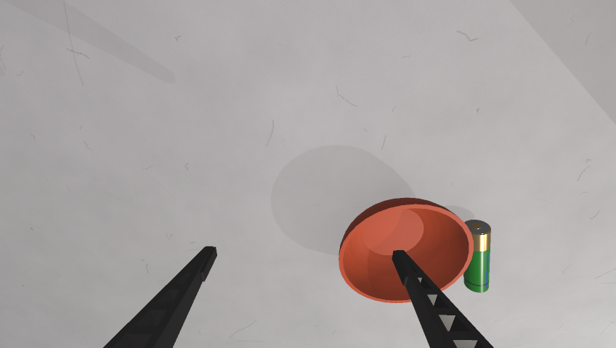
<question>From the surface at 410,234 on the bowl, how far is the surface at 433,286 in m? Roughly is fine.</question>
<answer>0.11</answer>
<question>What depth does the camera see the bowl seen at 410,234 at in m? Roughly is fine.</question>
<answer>0.2</answer>
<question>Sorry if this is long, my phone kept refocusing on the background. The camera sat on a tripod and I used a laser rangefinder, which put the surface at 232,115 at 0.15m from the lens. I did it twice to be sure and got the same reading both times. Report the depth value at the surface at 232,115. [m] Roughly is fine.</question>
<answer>0.15</answer>
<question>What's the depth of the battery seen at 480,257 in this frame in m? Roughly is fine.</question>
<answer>0.17</answer>
